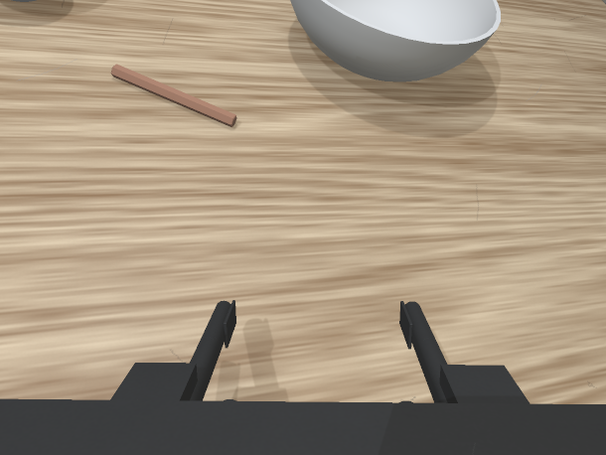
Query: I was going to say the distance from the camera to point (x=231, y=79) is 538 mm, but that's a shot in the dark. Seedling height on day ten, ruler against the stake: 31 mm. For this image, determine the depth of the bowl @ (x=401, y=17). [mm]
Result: Around 371 mm.
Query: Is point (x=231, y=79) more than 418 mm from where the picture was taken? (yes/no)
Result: no
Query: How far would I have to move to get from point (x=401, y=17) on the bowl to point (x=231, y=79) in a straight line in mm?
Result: The distance is about 157 mm.
